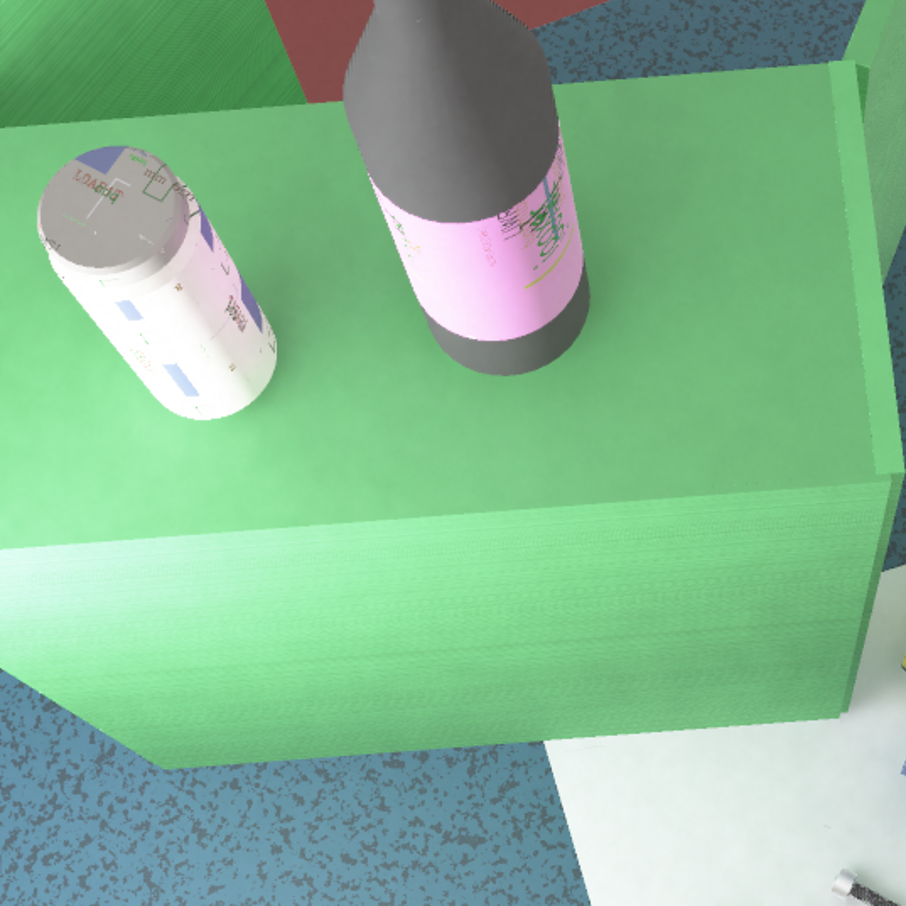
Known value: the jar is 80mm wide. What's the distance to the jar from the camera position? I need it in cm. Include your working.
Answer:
Actual span = 8.0 cm (as stated)
Edge pixels: (102, 328), (217, 236)
Apparent span = √((217 - 102)² + (328 - 236)²) = 147 px
Focal length ≈ 1850 px
Distance = focal length · actual span / apparent span = 1850 · 8.0 / 147 = 100.7 cm
